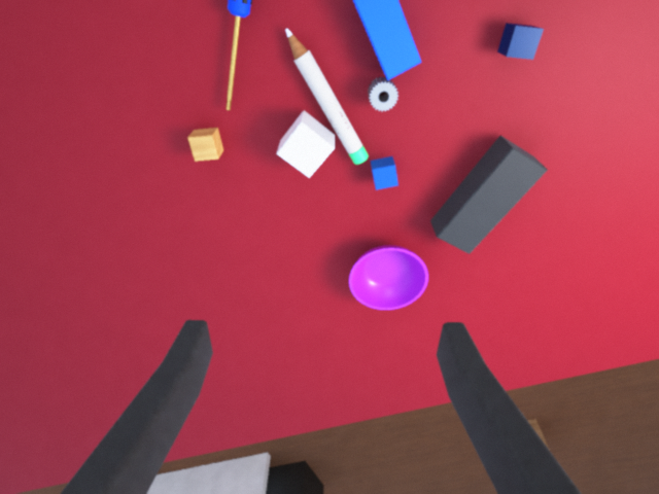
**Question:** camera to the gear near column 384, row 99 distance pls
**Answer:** 36.2 centimeters

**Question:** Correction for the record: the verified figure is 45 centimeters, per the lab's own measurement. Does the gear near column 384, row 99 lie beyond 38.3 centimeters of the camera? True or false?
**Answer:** True

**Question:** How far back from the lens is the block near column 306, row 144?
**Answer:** 44.9 centimeters

